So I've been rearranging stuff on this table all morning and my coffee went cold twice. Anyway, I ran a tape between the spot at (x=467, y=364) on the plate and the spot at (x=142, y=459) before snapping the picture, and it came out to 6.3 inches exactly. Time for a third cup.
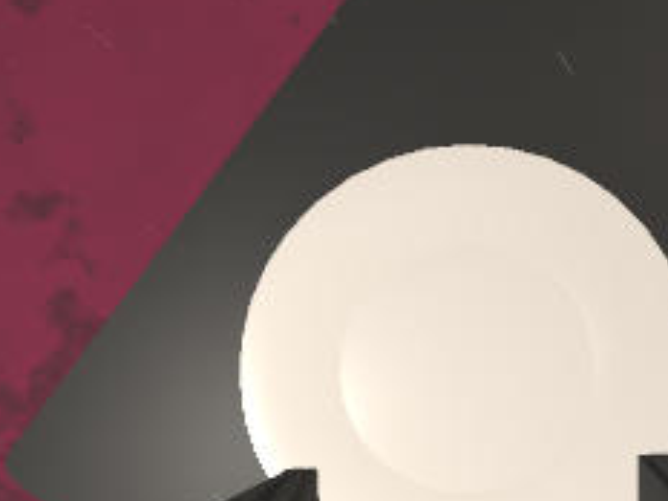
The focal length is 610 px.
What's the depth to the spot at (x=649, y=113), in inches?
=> The distance from the camera to the spot at (x=649, y=113) is 10.2 inches.
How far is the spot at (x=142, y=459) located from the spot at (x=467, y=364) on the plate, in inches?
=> Taking depth into account, the spot at (x=467, y=364) on the plate and the spot at (x=142, y=459) are 6.3 inches apart.
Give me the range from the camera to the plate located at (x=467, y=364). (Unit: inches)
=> The camera sees the plate located at (x=467, y=364) at a depth of 10.8 inches.
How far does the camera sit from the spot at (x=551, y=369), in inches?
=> The depth at the spot at (x=551, y=369) is 10.6 inches.
